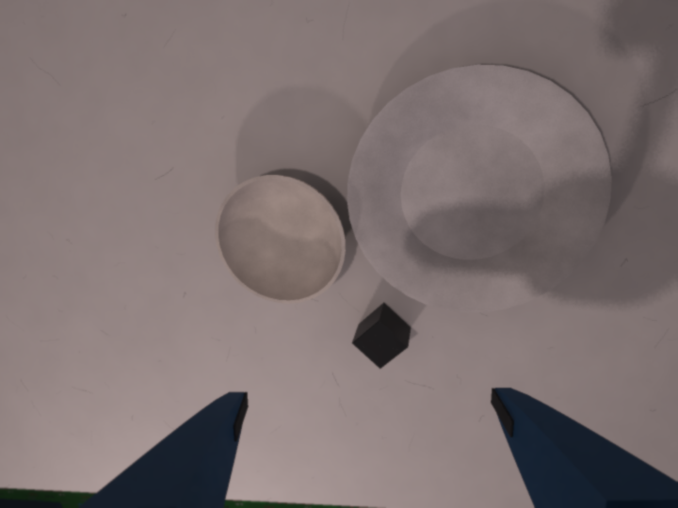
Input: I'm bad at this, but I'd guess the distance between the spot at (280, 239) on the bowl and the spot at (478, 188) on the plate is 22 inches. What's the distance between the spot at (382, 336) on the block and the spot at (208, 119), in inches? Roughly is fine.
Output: roughly 9 inches
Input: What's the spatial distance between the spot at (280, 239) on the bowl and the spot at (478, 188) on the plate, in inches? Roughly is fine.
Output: roughly 7 inches
